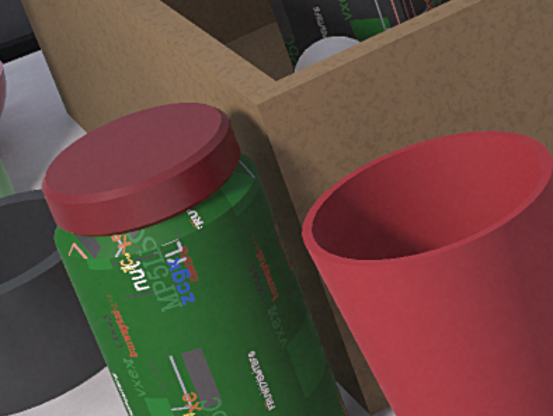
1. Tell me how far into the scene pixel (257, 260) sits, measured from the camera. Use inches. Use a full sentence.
The range from the camera to pixel (257, 260) is 24.8 inches.
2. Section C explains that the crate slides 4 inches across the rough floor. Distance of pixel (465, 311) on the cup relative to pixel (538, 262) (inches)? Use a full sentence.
The distance from pixel (465, 311) on the cup to pixel (538, 262) is 1 inch.
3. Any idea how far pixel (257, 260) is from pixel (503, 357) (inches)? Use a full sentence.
The Euclidean distance from pixel (257, 260) to pixel (503, 357) measures 3.5 inches.
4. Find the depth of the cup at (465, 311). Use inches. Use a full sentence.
The scene depth at the cup at (465, 311) is 22.5 inches.
